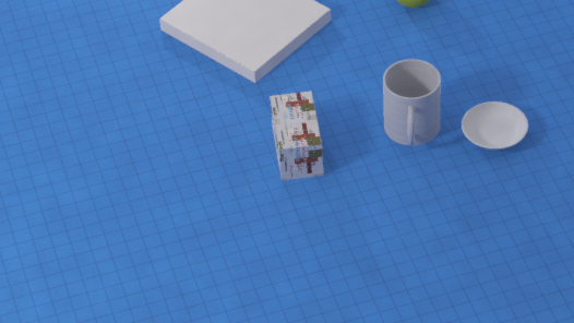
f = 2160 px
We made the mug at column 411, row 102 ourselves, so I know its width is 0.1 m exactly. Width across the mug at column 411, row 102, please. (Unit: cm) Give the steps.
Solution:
Real size ≈ 10.0 cm (your figure)
Answer: 10.0 cm
